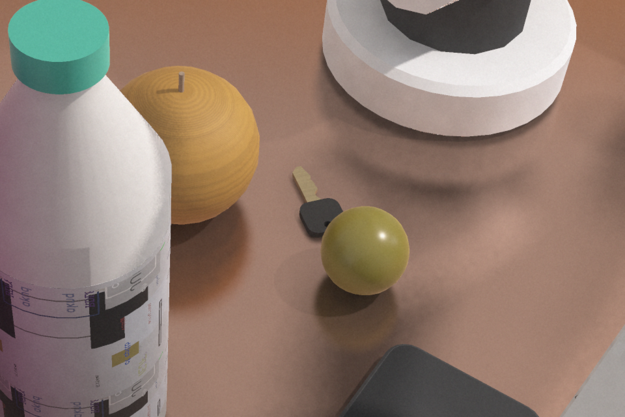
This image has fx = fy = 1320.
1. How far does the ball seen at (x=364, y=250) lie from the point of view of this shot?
Roughly 57.2 centimetres.
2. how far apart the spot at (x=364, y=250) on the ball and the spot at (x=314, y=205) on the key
Roughly 6.5 centimetres.
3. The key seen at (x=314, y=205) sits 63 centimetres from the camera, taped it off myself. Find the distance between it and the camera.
63 centimetres.
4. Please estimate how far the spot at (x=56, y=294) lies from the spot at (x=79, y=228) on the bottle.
Roughly 3 centimetres.
